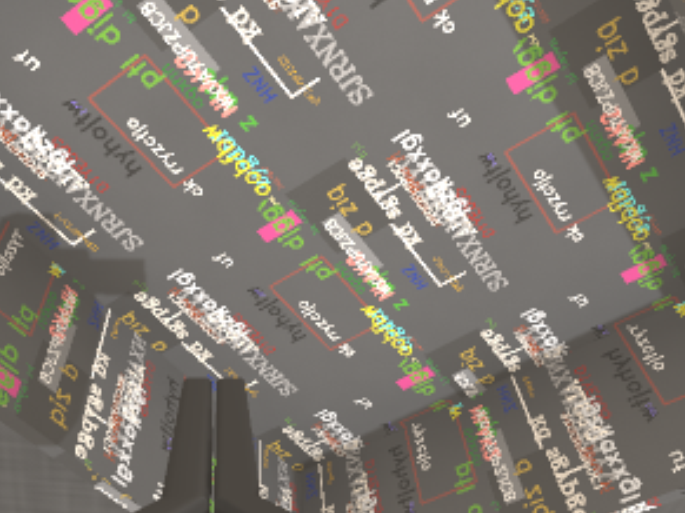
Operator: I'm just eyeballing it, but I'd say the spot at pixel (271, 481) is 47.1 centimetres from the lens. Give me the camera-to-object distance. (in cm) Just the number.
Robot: 25.6
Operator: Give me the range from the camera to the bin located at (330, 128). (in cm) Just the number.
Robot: 18.5
